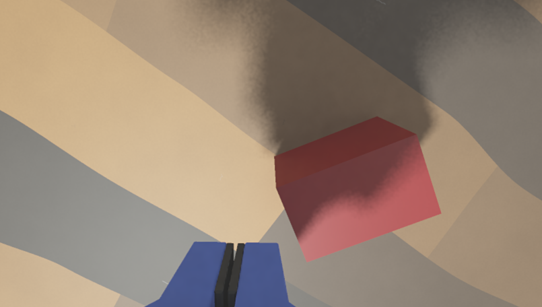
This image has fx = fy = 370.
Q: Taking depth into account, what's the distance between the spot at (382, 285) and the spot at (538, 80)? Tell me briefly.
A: Around 4.4in.
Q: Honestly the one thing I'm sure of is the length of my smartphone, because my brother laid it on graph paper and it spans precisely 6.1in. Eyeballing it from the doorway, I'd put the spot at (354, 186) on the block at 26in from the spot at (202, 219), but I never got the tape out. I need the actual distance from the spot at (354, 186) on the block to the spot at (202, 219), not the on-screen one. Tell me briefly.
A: Straight line: 3in.
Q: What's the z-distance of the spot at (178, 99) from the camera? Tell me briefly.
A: Looks like 6in.
